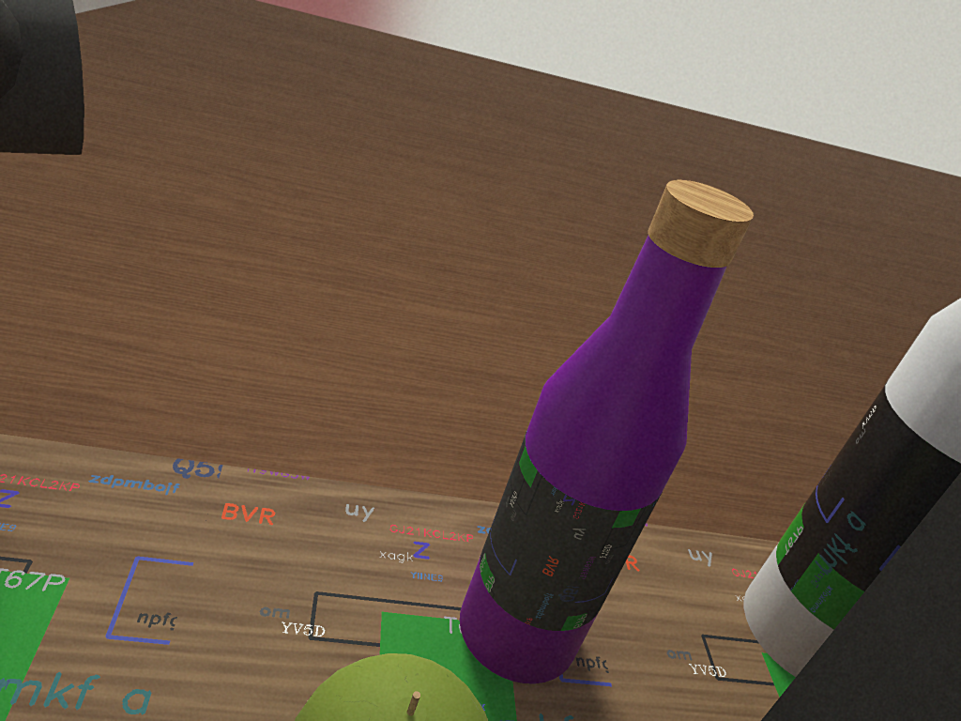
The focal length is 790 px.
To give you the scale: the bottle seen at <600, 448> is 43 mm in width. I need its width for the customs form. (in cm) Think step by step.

True span = 4.3 cm, as given
There's nothing to calculate: the width is 4.3 cm.
